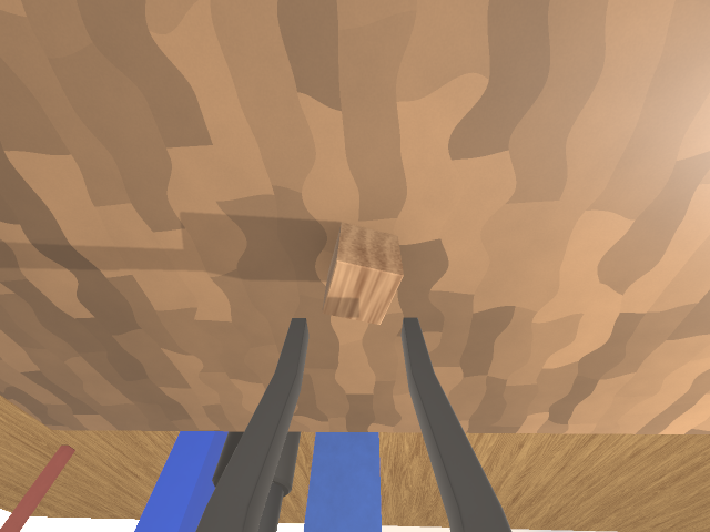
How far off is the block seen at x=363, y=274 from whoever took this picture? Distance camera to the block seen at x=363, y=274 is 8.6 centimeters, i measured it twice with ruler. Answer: 8.6 centimeters
